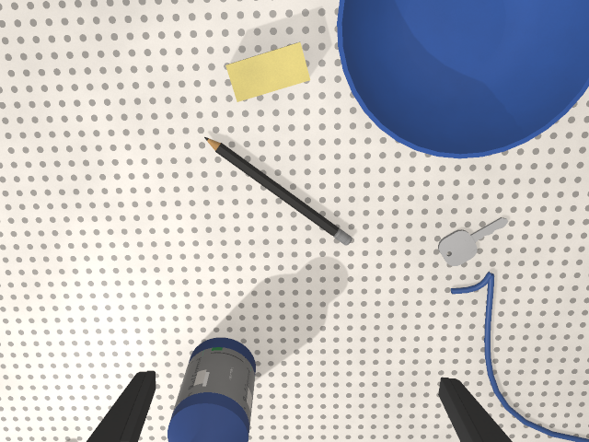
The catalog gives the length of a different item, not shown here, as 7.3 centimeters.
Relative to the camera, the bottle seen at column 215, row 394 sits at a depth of 36.7 centimeters.
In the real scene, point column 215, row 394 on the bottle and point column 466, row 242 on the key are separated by 21.6 centimeters, point to point.
